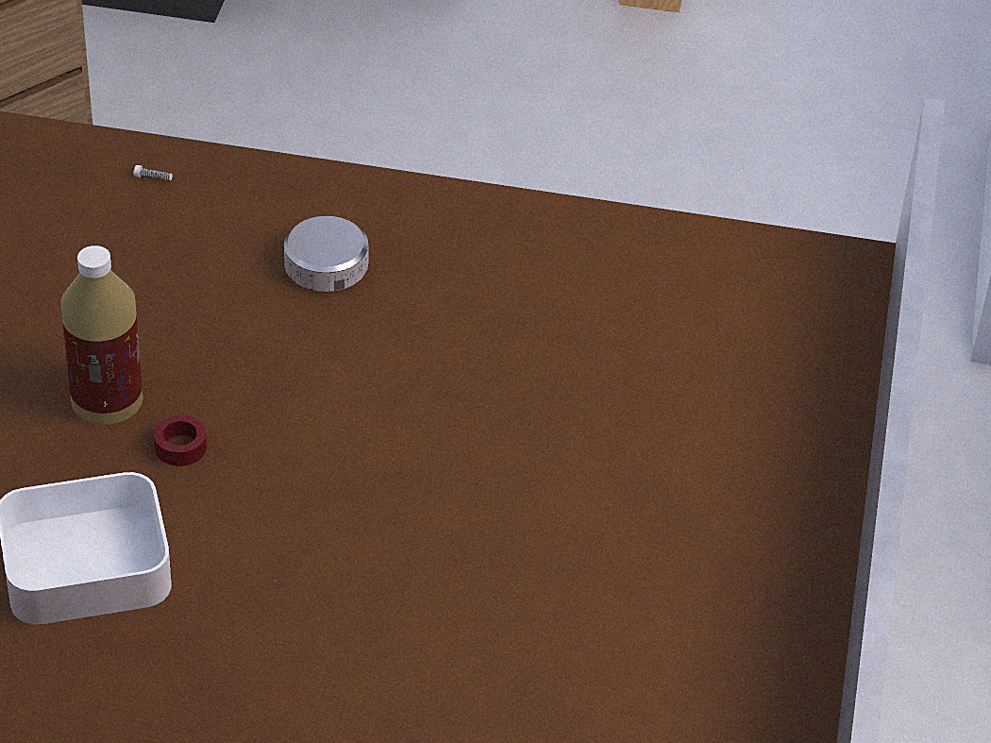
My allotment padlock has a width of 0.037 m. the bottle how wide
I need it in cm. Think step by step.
Distance ≈ 239.2 cm
Opposite edges: (64, 338), (137, 331)
Size in pixels = √((137 - 64)² + (338 - 331)²) = 73 px
Focal length ≈ 2570 px
Physical size = distance × size in pixels / focal length = 239.2 × 73 / 2570 = 6.8 cm
